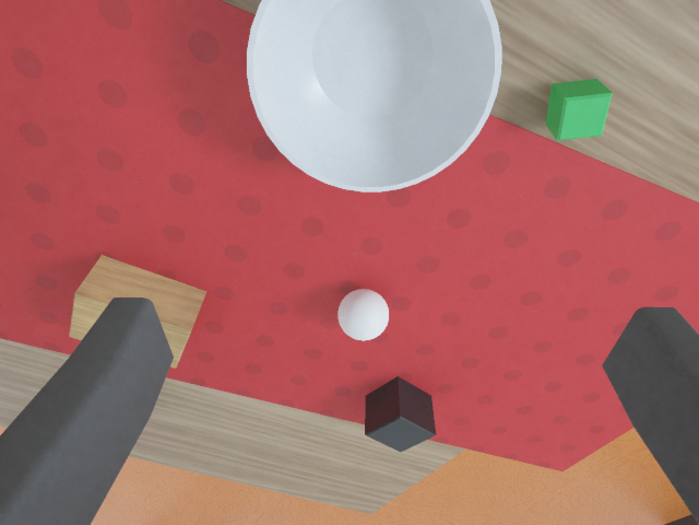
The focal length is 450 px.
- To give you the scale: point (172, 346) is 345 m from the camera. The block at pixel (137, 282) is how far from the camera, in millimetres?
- 341 mm
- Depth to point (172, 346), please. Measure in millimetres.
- It looks closer to 345 mm, so I'd double-check that 345 m.
